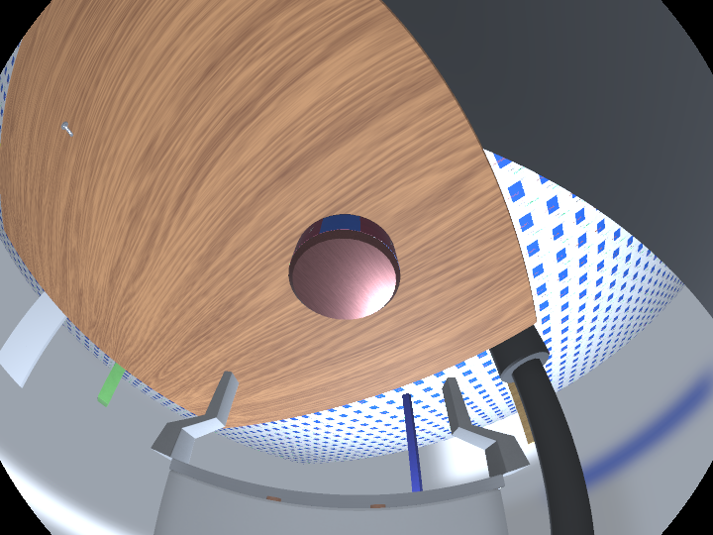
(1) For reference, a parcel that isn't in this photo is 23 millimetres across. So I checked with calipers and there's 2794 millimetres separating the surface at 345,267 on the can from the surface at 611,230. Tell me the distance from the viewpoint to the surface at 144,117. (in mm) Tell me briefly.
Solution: Depth: 179 millimetres.
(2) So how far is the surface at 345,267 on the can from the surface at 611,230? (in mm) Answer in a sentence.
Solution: It's 2794 millimetres, as stated.
